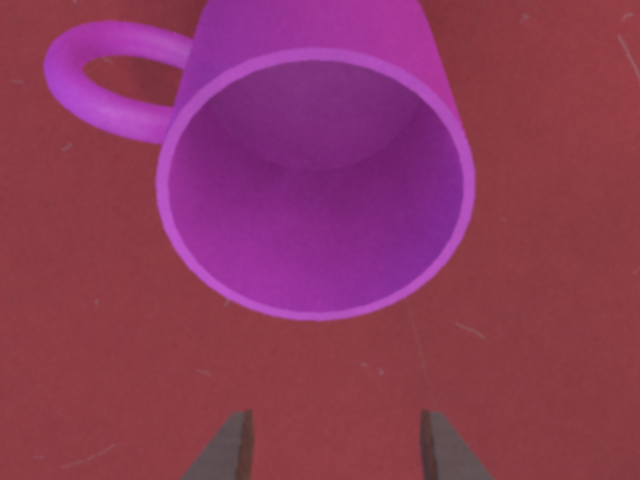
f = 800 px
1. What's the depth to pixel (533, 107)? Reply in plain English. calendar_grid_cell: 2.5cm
29cm from the camera.
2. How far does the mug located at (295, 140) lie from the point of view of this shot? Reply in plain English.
I'd estimate 30cm.
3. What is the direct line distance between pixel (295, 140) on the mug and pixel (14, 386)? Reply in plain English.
roughly 18cm
